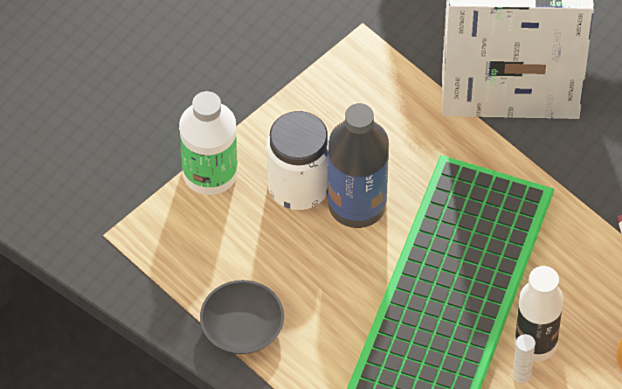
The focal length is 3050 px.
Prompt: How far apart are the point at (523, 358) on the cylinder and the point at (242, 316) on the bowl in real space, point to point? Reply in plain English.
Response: That's roughly 0.31 m.

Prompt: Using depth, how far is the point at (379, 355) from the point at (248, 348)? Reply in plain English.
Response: 0.14 m or so.

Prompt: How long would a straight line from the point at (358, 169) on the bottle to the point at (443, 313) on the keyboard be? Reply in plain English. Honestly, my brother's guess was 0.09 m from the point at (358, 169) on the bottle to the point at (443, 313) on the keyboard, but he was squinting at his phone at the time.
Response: About 0.18 m apart.

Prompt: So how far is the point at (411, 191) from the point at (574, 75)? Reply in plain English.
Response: About 0.22 m apart.

